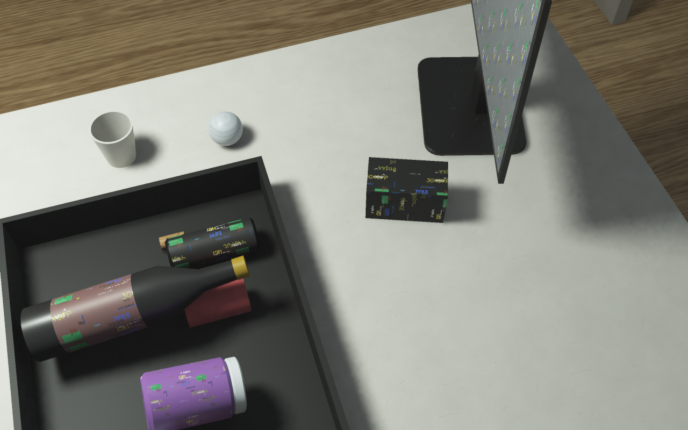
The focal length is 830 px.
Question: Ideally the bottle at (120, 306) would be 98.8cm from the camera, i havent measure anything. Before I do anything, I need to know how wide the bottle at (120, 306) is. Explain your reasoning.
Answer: Depth ≈ 110.7 cm
Endpoints: (127, 275), (144, 328)
Apparent size = sqrt((144 - 127)^2 + (328 - 275)^2) = 56 px
Physical size = depth * apparent size / focal length = 110.7 * 56 / 830 = 7.5 cm
